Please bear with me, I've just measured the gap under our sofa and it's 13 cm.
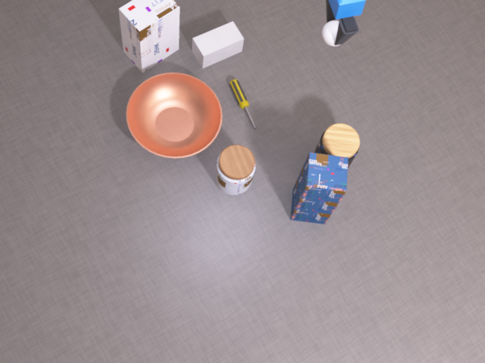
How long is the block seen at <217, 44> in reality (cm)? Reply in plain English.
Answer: Roughly 11 cm.
